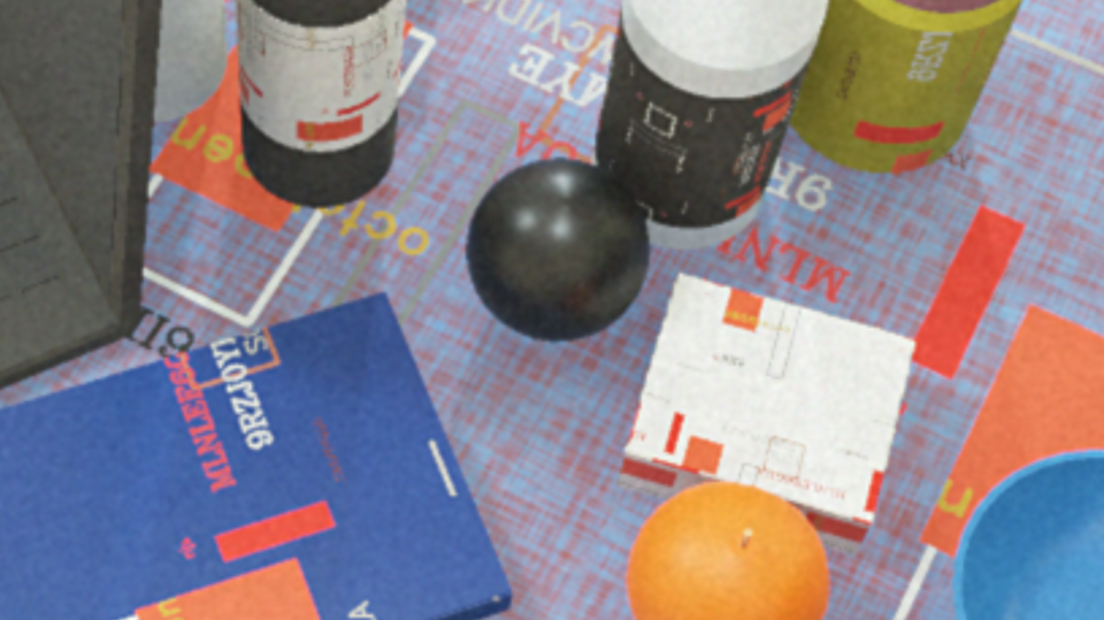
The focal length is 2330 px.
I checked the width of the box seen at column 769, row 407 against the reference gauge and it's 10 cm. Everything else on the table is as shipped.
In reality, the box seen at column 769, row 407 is 10 cm wide.
